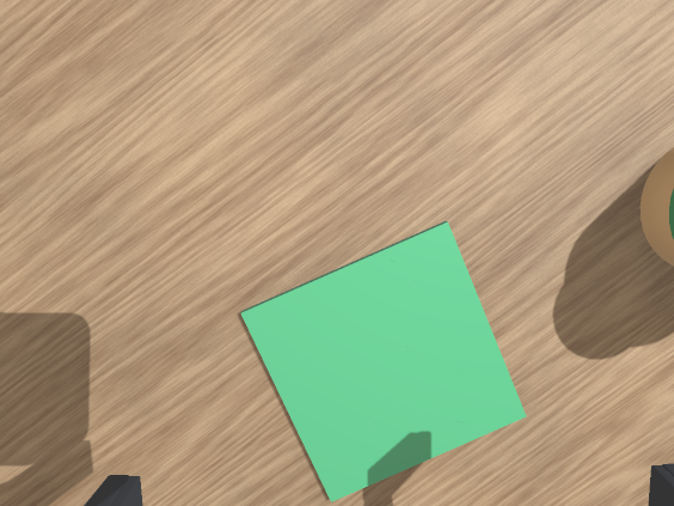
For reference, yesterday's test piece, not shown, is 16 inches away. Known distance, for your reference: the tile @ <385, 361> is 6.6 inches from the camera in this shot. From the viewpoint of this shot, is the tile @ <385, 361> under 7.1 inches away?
Yes
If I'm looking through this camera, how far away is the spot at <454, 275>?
About 6.5 inches
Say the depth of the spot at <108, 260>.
About 6.3 inches
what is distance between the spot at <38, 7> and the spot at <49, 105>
About 1 inch
